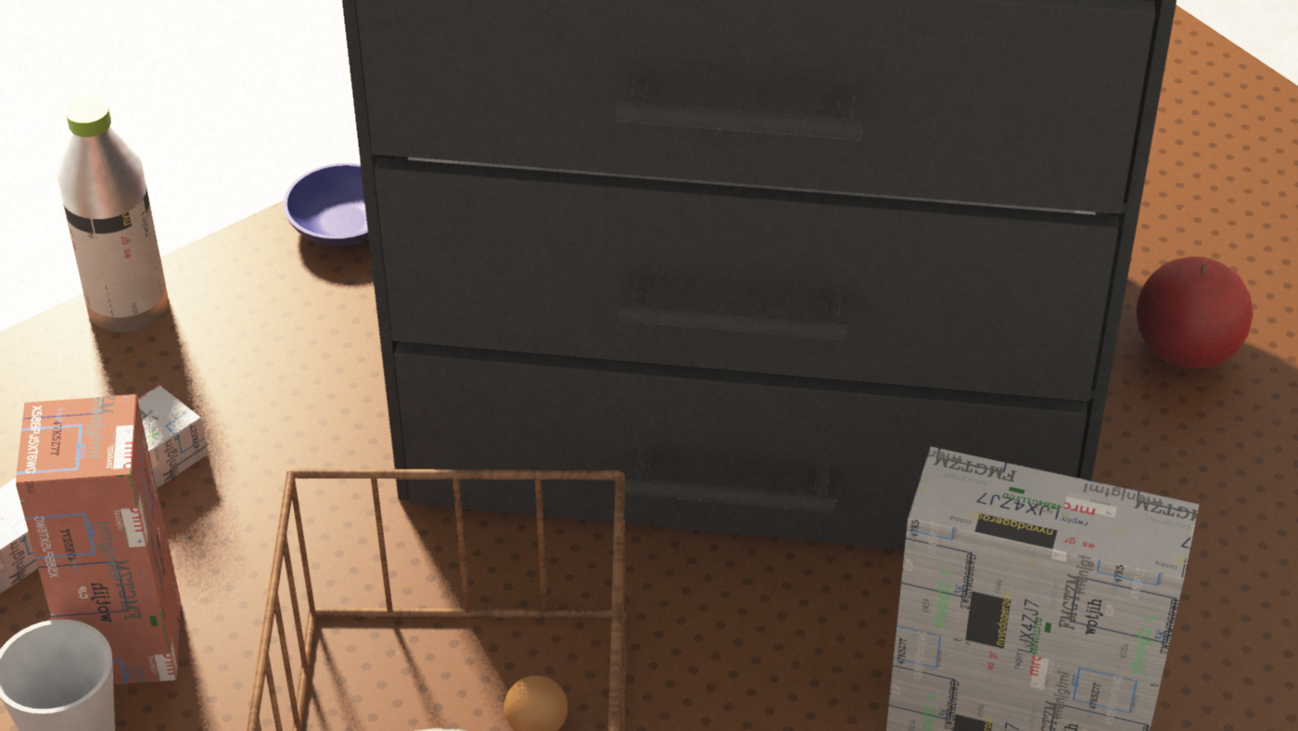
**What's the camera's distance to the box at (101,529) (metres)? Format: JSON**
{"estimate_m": 1.5}

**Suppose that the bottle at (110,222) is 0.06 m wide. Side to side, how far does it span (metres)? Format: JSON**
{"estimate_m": 0.06}

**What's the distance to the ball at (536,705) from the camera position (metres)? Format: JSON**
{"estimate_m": 1.58}

